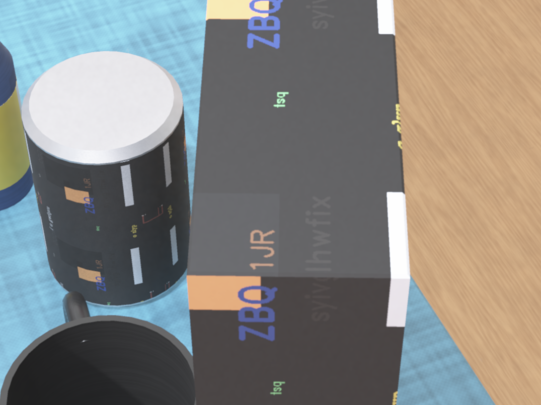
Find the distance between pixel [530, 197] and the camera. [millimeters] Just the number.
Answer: 1804
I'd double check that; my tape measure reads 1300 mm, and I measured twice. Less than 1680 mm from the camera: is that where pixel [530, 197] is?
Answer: yep
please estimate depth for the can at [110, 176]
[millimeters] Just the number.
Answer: 452
